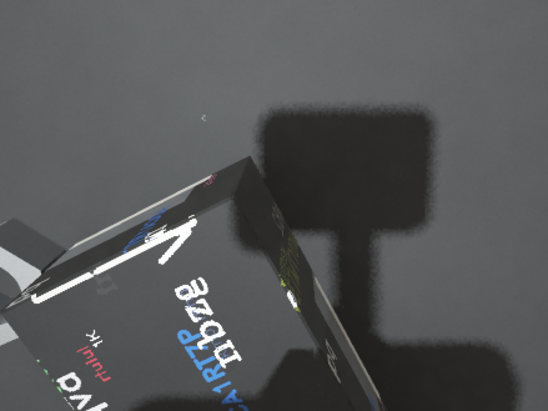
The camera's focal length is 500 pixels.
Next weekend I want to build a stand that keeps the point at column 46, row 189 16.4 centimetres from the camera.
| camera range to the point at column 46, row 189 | 19.3 centimetres |
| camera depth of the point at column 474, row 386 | 21.2 centimetres |
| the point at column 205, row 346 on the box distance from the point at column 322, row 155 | 8 centimetres |
